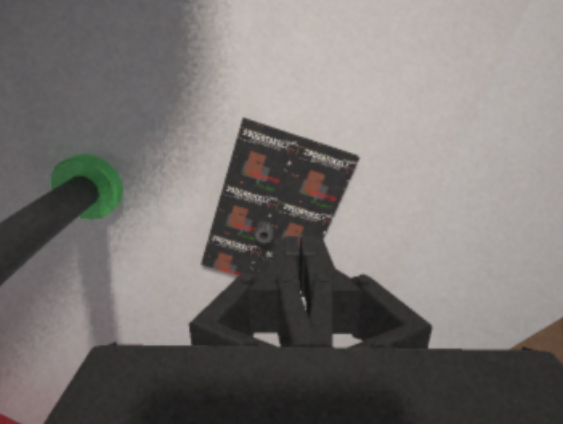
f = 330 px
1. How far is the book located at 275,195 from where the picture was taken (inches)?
The book located at 275,195 is at a depth of 17.2 inches.
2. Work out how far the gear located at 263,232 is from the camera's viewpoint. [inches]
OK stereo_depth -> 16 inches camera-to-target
In camera coordinates, the gear located at 263,232 has a depth of 16 inches.
